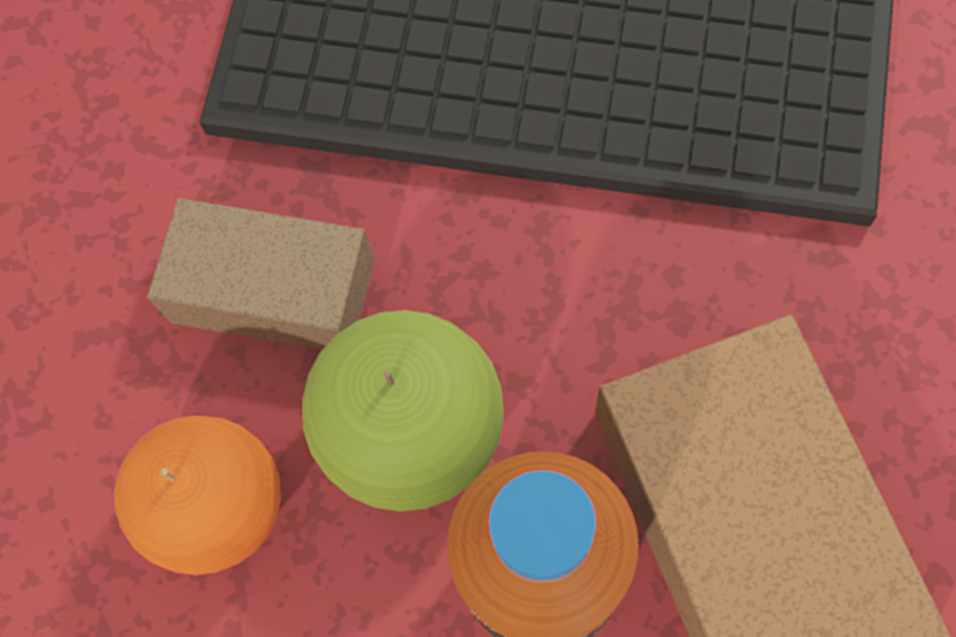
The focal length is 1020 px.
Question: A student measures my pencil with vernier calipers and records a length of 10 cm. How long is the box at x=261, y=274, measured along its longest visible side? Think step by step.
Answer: Depth ≈ 42.6 cm
Edges: (160, 257), (366, 293)
Span in the image = √((366 - 160)² + (293 - 257)²) = 209 px
True span = depth · span in the image / focal length = 42.6 · 209 / 1020 = 8.7 cm
